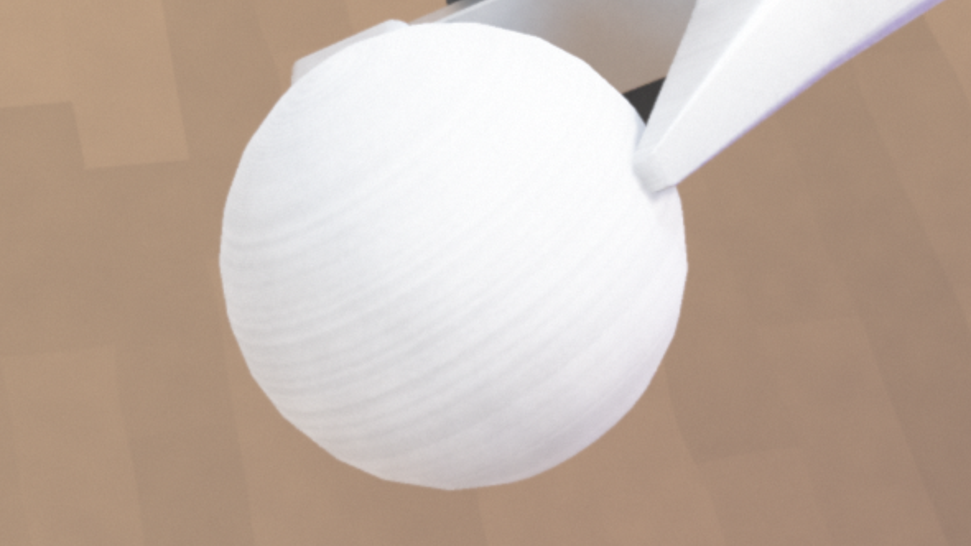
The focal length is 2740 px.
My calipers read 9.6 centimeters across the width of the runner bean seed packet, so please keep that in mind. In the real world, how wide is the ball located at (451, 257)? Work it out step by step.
Depth ≈ 37.8 cm
Edge pixels: (243, 357), (632, 168)
Apparent span = √((632 − 243)² + (357 − 168)²) = 432 px
Actual span = depth × apparent span / focal length = 37.8 × 432 / 2740 = 6.0 cm
